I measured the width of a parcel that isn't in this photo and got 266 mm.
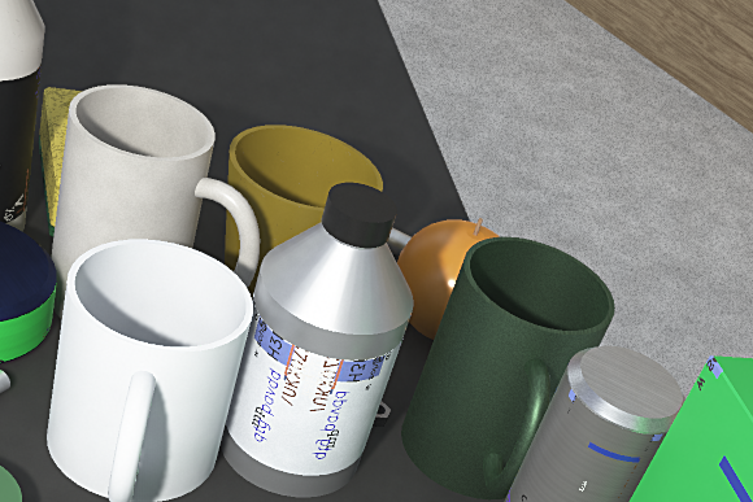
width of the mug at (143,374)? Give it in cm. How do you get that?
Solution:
Depth ≈ 53.0 cm
Edge pixels: (58, 353), (231, 396)
Apparent span = √((231 − 58)² + (396 − 353)²) = 178 px
Focal length ≈ 1240 px
Actual span = depth × apparent span / focal length = 53.0 × 178 / 1240 = 7.6 cm
